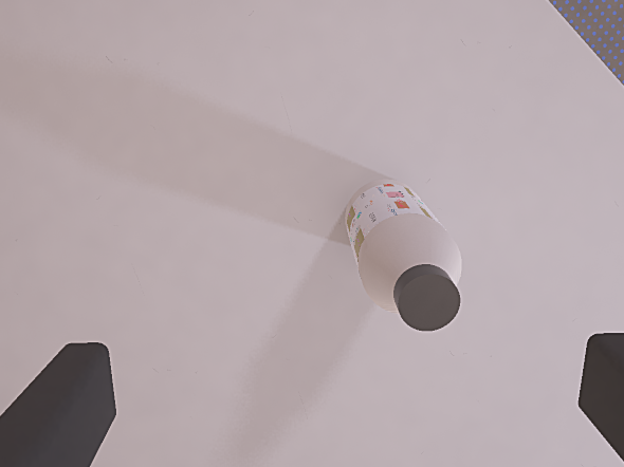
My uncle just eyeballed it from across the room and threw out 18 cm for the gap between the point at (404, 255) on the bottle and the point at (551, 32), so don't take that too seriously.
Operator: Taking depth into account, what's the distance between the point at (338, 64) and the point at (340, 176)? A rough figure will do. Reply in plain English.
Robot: Going straight from the point at (338, 64) to the point at (340, 176) covers 7 cm.
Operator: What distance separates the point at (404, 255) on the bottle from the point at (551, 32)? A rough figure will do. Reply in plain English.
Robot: Between the point at (404, 255) on the bottle and the point at (551, 32), the distance is 20 cm.
